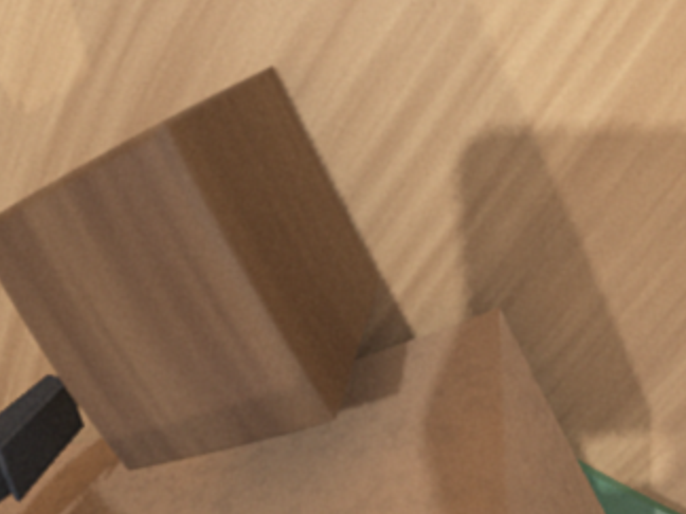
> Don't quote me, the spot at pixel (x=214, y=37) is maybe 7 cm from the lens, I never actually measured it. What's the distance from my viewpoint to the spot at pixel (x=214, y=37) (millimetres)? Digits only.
93
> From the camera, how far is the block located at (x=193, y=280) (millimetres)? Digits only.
66
